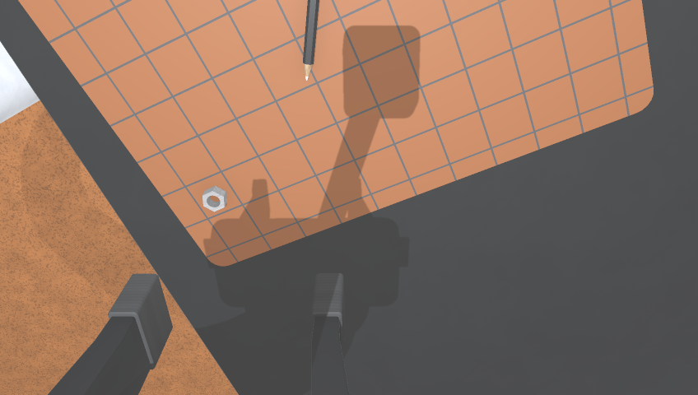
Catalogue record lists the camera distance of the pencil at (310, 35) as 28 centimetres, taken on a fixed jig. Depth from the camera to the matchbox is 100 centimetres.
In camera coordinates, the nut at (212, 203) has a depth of 34 centimetres.
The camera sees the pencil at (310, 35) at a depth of 28 centimetres.
